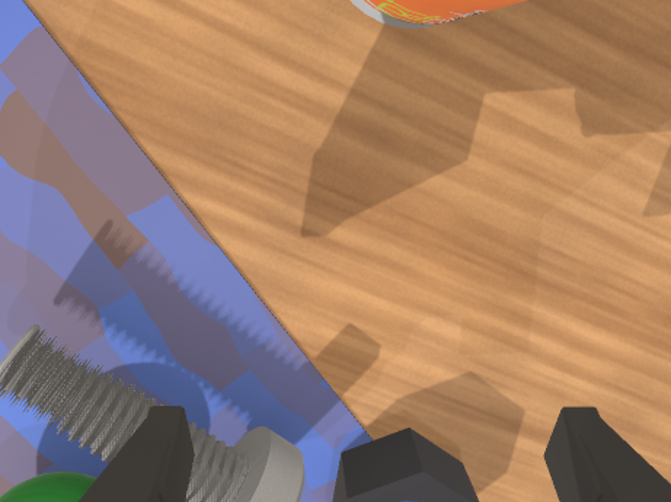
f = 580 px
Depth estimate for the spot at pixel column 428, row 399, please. Somewhere near 17.2 cm.
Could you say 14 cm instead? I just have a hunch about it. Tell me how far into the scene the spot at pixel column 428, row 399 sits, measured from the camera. About 17.2 cm from the camera.
